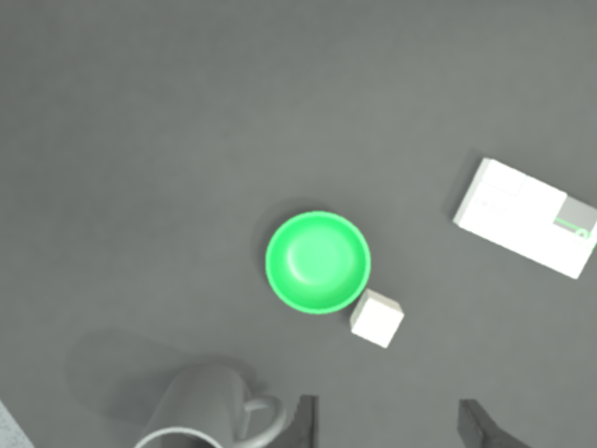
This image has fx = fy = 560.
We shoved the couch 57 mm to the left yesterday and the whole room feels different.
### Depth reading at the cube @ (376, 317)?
454 mm.

